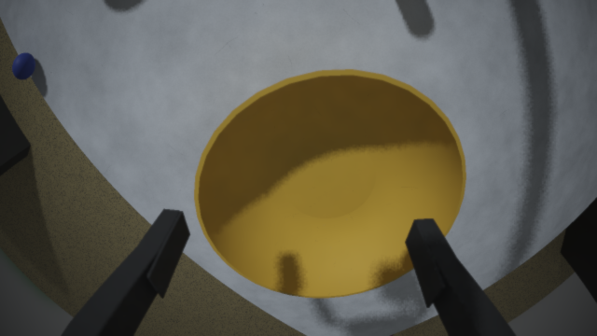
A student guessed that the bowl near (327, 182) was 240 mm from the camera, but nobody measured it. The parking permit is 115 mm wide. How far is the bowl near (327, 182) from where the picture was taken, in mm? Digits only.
204
